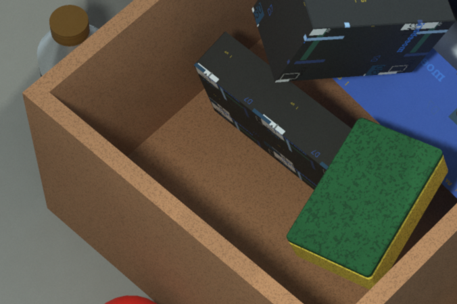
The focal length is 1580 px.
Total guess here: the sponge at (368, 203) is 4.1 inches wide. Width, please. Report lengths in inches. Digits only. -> 3
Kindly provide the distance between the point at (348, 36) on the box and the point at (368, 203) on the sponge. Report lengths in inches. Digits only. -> 4.7
